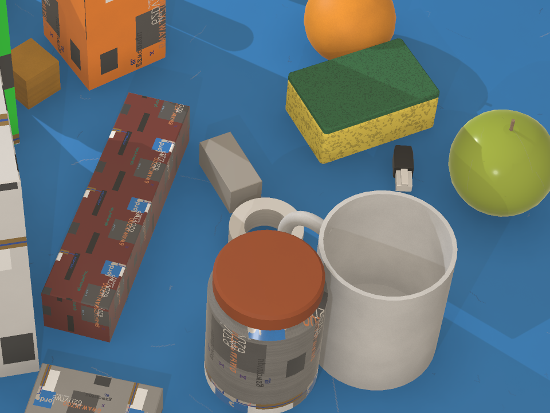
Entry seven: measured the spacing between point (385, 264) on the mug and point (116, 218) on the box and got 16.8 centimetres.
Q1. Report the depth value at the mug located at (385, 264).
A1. ~102.1 centimetres

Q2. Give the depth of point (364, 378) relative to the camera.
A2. ~98.4 centimetres

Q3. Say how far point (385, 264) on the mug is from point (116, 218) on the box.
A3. 16.8 centimetres

